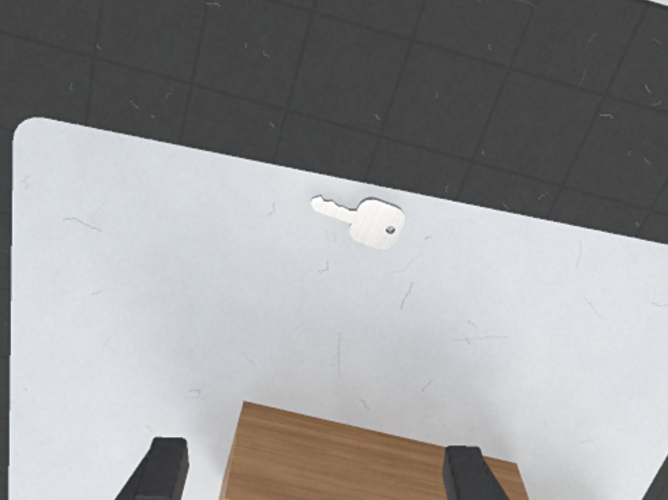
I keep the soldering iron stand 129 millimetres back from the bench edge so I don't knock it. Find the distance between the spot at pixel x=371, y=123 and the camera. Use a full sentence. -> The z-distance from the camera to the spot at pixel x=371, y=123 is 263 millimetres.
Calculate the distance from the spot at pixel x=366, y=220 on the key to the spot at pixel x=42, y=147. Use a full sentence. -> The Euclidean distance from the spot at pixel x=366, y=220 on the key to the spot at pixel x=42, y=147 measures 143 millimetres.
